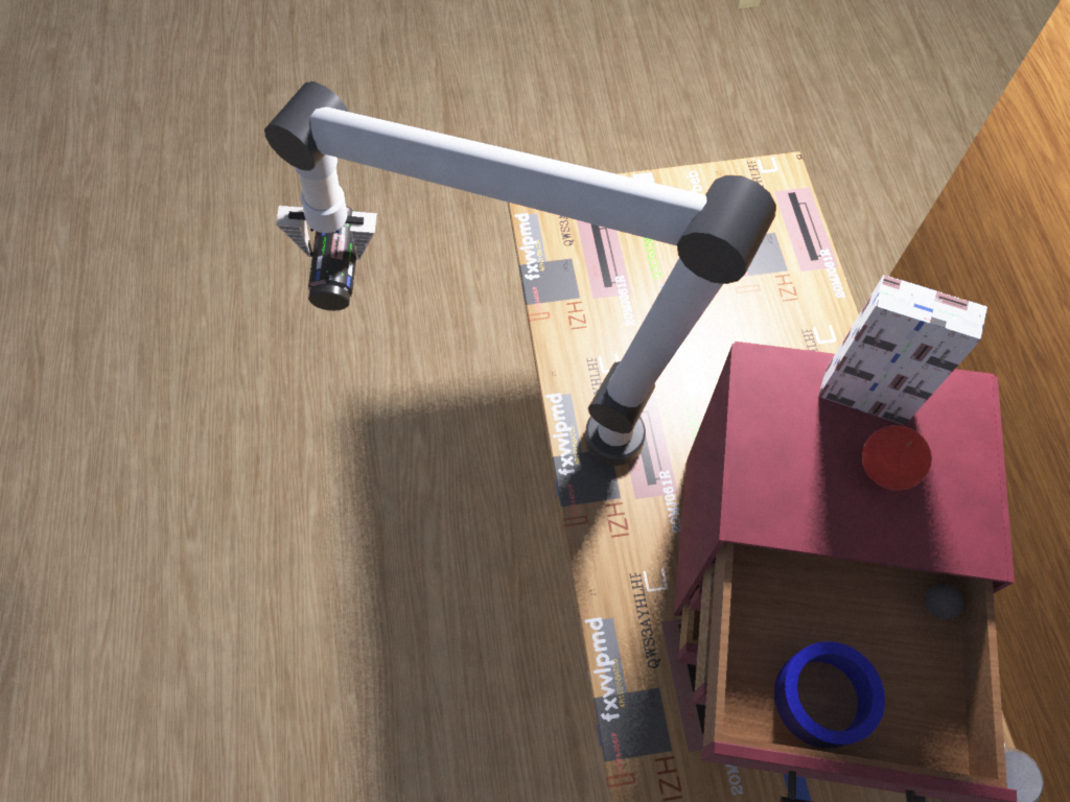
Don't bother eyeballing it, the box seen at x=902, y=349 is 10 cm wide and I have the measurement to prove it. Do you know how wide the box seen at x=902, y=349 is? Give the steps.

Actual span = 10.0 cm (from the question)
So the width is 10.0 cm.
